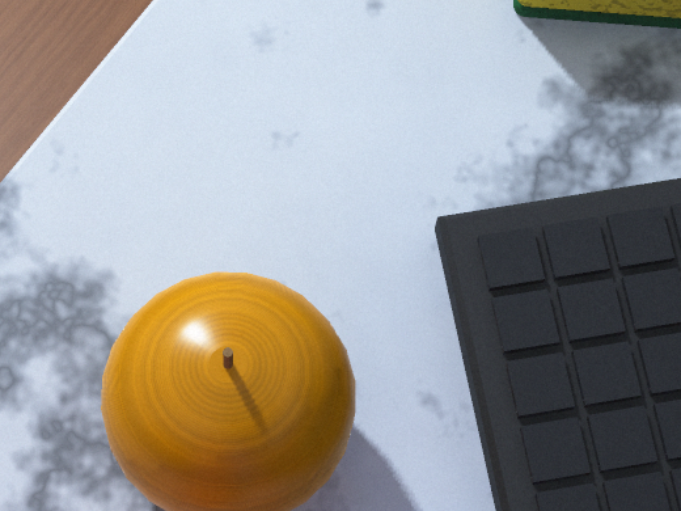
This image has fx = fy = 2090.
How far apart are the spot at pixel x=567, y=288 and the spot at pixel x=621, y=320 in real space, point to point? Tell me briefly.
Just about 17 mm.
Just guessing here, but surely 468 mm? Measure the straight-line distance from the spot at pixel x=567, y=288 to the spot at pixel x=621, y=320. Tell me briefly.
Somewhere around 17 mm.
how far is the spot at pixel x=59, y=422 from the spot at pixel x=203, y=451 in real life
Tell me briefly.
74 mm or so.
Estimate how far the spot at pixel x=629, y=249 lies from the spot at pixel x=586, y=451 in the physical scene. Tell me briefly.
Close to 60 mm.
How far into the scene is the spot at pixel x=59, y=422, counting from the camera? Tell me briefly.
Looks like 590 mm.
